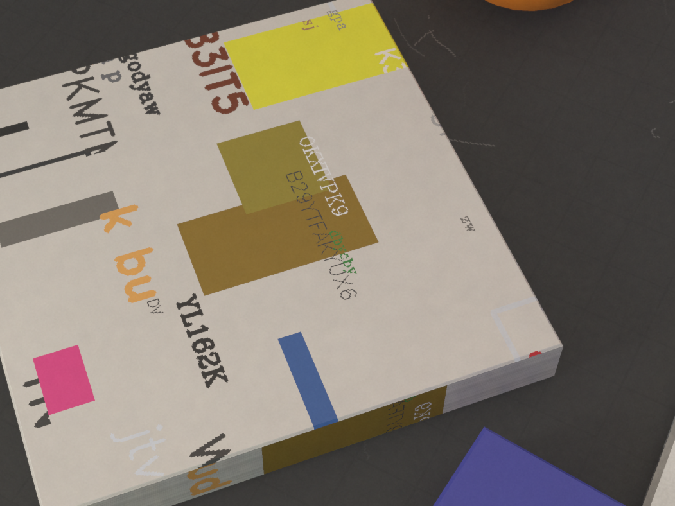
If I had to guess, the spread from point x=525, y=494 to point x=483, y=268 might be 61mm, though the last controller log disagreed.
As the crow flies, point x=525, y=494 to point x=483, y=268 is 81mm.
